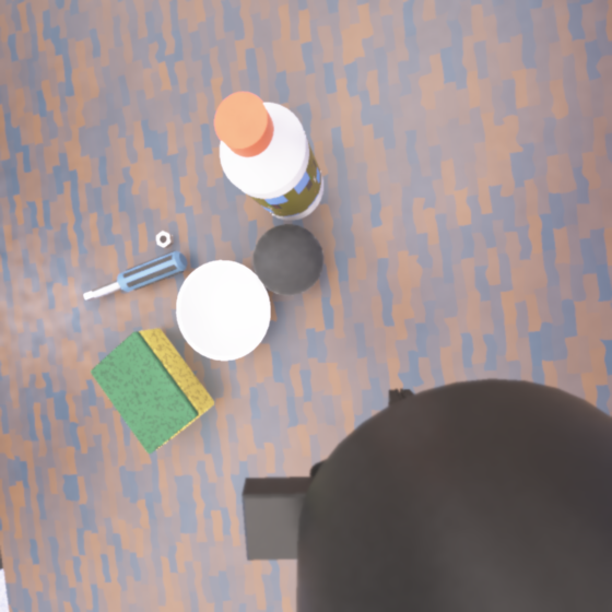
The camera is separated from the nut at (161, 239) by 33 cm.
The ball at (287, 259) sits 26 cm from the camera.
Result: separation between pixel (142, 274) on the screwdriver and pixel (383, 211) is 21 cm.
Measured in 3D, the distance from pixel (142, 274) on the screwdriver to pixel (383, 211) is 21 cm.
